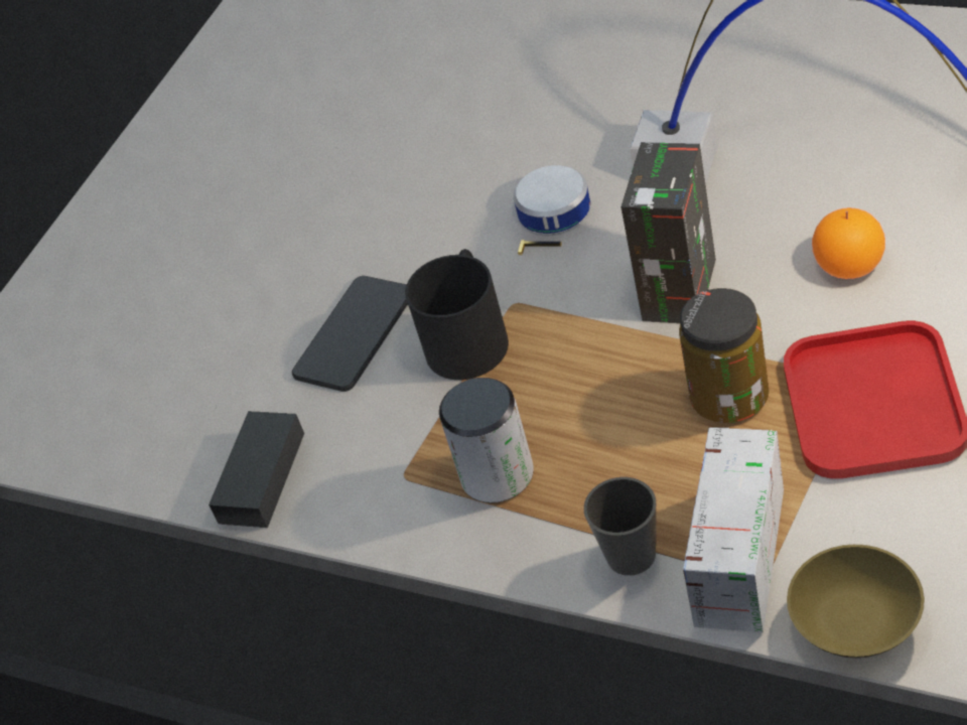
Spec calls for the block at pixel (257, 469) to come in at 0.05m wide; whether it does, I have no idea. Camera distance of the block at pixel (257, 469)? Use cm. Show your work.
Physical size ~ 6.3 cm
Edge pixels: (228, 457), (285, 480)
Size in the image = sqrt((285 - 228)**2 + (480 - 457)**2) = 61 px
Focal length ~ 1710 px
Distance from the camera = focal length * physical size / size in the image = 1710 * 6.3 / 61 = 176.6 cm
